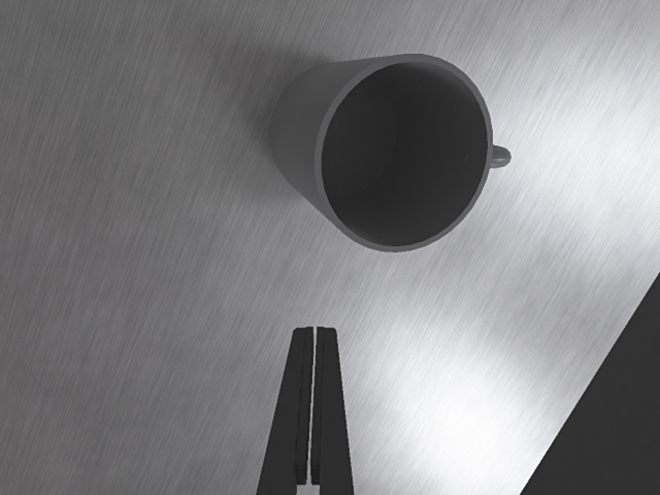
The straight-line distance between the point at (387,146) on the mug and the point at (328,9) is 9 centimetres.
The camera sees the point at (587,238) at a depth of 38.9 centimetres.
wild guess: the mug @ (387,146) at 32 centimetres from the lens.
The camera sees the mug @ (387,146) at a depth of 30.1 centimetres.
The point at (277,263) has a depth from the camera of 30.9 centimetres.
